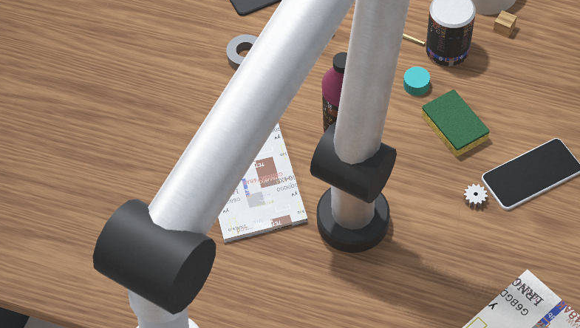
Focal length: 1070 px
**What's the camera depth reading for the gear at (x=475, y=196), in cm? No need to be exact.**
165

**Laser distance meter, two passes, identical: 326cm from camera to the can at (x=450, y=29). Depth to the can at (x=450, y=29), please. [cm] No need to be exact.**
326

